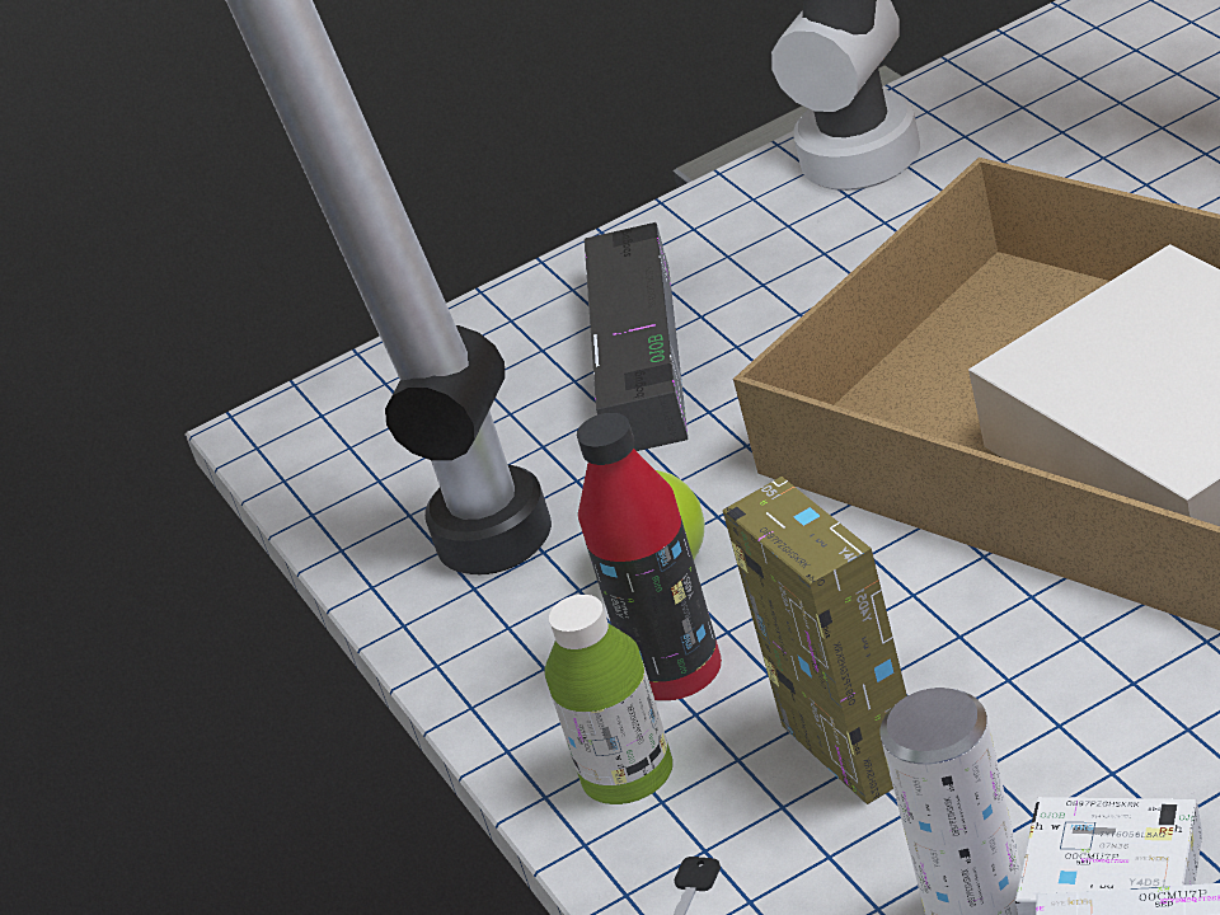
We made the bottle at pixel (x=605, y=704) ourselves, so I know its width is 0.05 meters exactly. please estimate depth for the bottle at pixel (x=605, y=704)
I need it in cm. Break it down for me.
True span = 5.0 cm (given)
Edge pixels: (558, 713), (649, 683)
Span in pixels = sqrt((649 - 558)^2 + (713 - 683)^2) = 96 px
Focal length: about 2990 px
Depth = focal length * true span / span in pixels = 2990 * 5.0 / 96 = 155.7 cm
